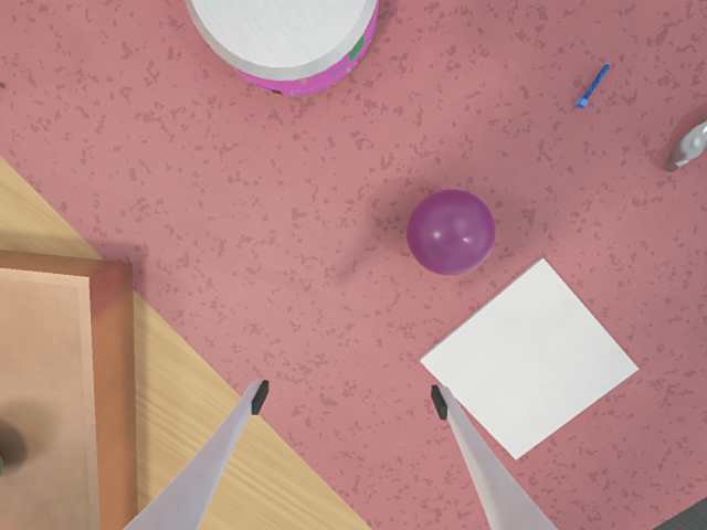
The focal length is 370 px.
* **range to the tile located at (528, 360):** 21.6 centimeters
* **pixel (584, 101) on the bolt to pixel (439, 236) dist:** 10.7 centimeters
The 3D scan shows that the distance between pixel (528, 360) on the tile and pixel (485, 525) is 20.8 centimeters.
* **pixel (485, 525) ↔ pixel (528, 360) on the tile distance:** 20.8 centimeters
